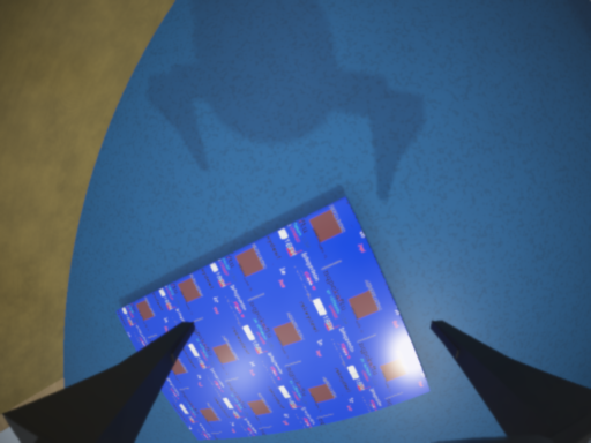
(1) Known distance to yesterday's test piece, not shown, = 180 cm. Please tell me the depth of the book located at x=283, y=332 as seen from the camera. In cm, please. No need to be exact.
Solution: The book located at x=283, y=332 has a depth from the camera of 20 cm.
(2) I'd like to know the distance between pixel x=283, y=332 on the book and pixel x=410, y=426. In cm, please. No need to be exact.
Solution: Going straight from pixel x=283, y=332 on the book to pixel x=410, y=426 covers 15 cm.
